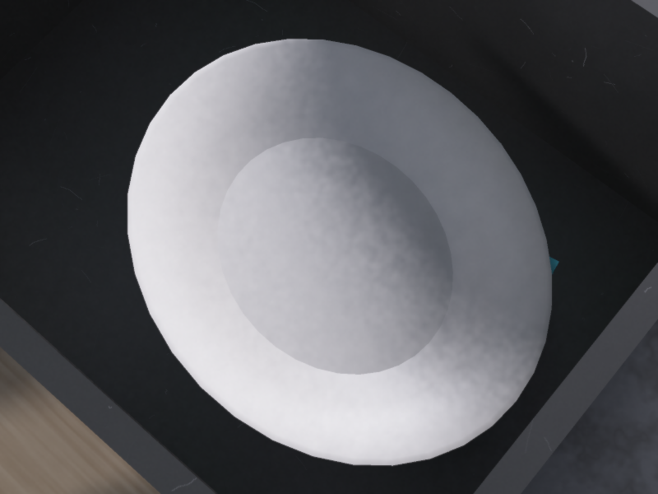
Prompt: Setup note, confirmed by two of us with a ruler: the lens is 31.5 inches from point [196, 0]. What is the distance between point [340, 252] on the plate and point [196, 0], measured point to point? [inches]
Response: 11 inches

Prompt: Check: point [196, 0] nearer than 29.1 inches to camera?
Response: no

